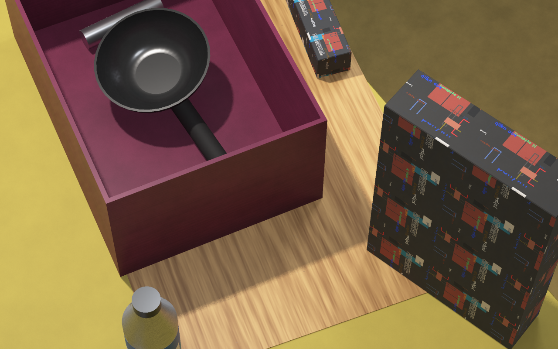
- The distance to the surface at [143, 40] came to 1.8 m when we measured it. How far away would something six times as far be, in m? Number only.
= 10.8
